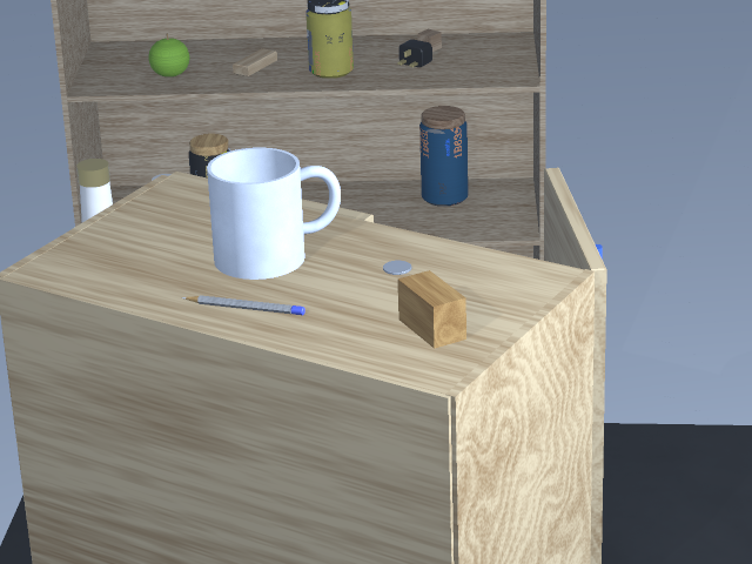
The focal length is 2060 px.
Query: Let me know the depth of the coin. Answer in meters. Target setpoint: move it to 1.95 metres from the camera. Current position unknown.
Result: about 1.71 metres
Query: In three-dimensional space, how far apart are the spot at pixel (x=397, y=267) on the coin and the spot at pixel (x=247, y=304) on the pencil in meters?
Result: about 0.14 metres
